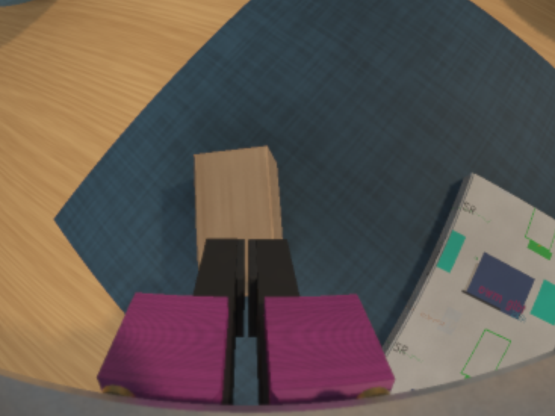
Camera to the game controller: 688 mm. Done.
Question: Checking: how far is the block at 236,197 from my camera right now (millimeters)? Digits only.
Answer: 135

